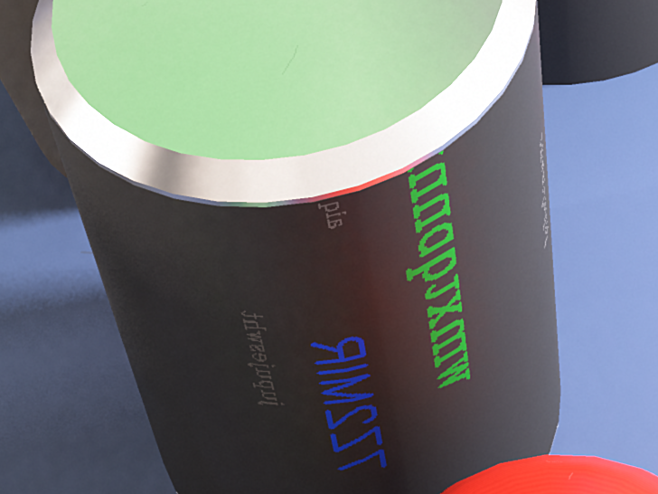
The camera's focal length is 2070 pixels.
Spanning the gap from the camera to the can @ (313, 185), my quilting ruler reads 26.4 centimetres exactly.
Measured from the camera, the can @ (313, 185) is 26.4 centimetres away.
